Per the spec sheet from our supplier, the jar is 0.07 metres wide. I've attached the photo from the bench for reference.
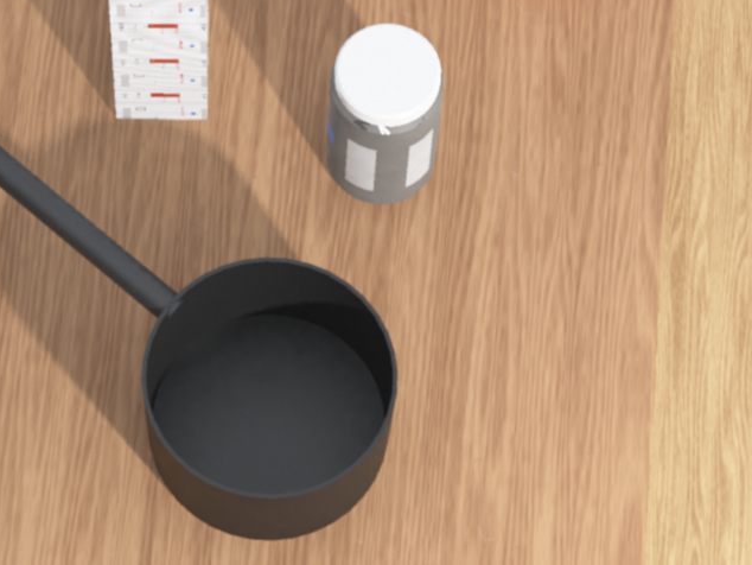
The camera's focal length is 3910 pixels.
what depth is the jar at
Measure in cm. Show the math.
Real size ≈ 7.0 cm (given)
Endpoints: (329, 110), (439, 117)
Size in the image = √((439 − 329)² + (117 − 110)²) = 110 px
Distance from the camera = focal length × real size ÷ size in the image = 3910 × 7.0 ÷ 110 = 248.8 cm
